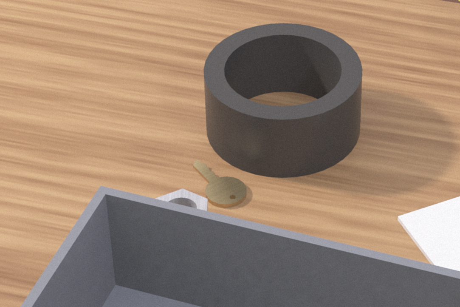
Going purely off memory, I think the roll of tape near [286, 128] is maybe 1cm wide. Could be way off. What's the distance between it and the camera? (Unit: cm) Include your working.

True size ≈ 10.0 cm
Edges: (205, 100), (361, 100)
Size in the image = 361 - 205 = 156 px
Focal length ≈ 1520 px
Distance = focal length * true size / size in the image = 1520 * 10.0 / 156 = 97.4 cm
